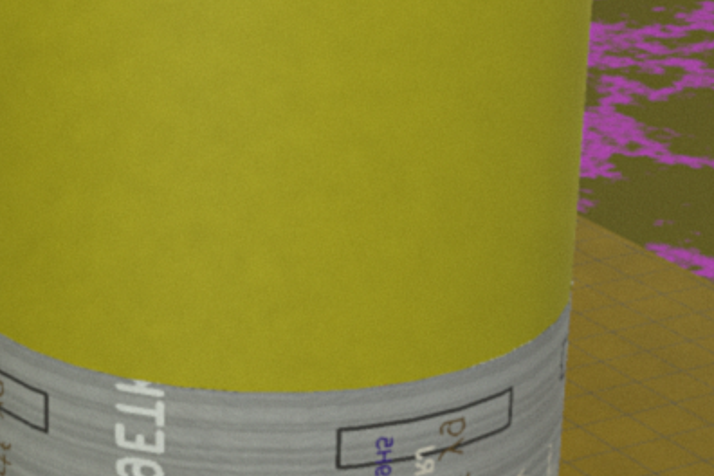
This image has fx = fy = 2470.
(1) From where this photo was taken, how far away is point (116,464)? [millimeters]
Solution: 322
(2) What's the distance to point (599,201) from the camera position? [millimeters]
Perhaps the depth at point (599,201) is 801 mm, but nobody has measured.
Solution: 3037
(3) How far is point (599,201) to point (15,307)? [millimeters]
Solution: 2733
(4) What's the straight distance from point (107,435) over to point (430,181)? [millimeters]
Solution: 54
